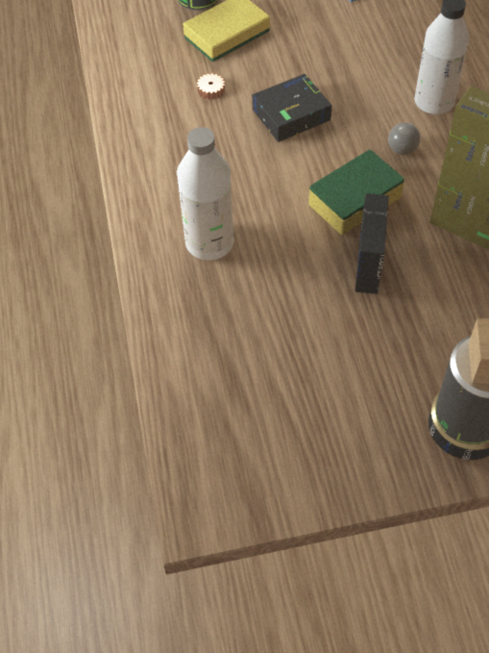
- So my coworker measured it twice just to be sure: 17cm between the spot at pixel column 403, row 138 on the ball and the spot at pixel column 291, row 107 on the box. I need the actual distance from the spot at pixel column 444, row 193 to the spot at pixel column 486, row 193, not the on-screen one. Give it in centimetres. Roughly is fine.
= 6
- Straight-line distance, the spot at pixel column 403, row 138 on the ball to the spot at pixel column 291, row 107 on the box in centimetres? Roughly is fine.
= 17
